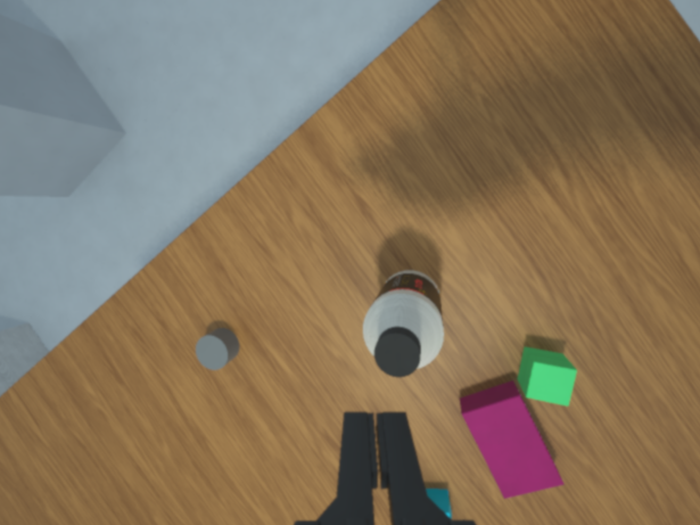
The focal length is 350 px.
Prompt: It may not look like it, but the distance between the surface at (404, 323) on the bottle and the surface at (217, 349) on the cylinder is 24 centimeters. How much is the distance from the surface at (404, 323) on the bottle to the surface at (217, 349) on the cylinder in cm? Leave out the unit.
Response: 24

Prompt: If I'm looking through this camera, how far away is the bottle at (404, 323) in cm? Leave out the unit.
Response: 23.5

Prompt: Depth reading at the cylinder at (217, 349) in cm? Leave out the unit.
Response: 38.1

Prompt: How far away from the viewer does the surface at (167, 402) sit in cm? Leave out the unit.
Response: 44.2

